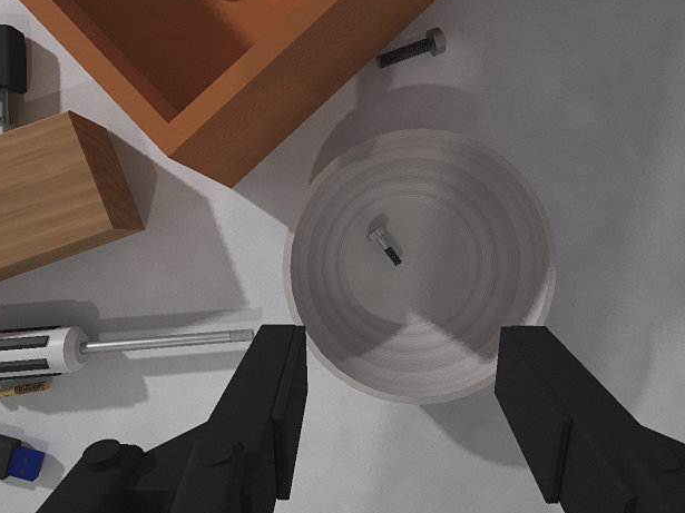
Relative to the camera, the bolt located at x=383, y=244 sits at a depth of 21 cm.
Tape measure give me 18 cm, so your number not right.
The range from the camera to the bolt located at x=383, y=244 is 18 cm.
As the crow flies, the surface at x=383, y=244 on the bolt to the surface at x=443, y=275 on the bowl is 2.8 cm.
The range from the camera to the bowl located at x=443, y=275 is 18.7 cm.
